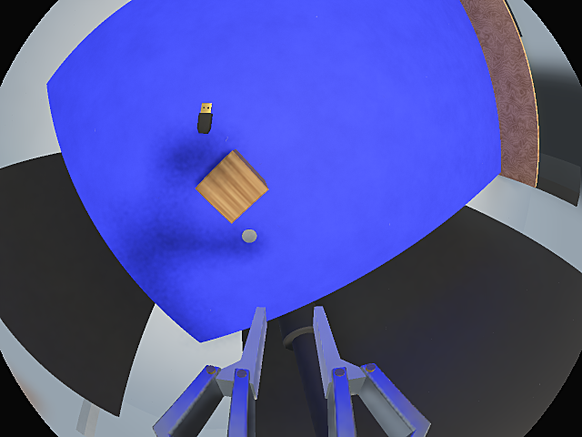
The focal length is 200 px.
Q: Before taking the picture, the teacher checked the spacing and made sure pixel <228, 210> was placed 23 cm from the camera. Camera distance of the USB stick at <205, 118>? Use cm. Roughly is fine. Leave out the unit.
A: 23
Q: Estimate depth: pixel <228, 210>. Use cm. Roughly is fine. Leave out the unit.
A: 23
